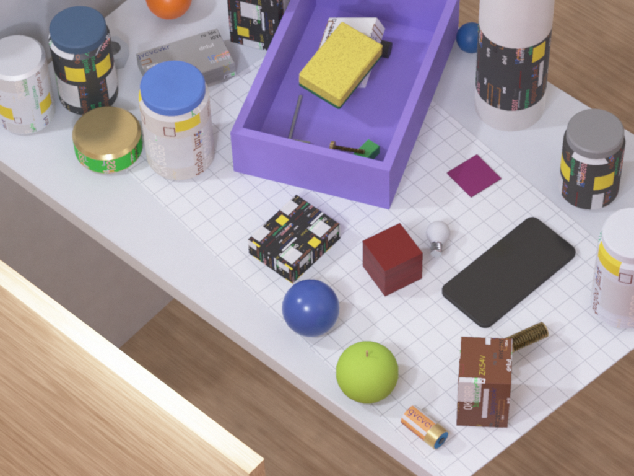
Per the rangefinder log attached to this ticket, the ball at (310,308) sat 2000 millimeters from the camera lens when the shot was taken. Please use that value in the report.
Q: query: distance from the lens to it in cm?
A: 200 centimetres
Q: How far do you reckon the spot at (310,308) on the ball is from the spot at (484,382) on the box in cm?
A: 19 centimetres
